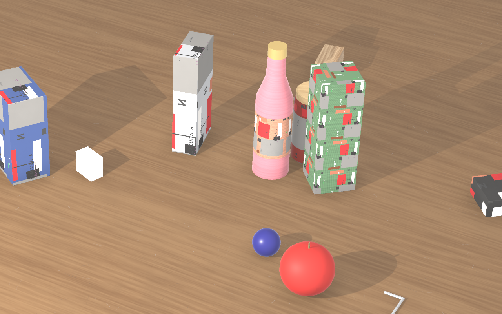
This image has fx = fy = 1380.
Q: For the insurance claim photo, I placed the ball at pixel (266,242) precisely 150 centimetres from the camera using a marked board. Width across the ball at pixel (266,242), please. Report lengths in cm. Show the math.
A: Depth = 150.0 cm (given)
Edges: (252, 242), (280, 242)
Span in pixels = 280 - 252 = 28 px
True span = depth * span in pixels / focal length = 150.0 * 28 / 1380 = 3.0 cm
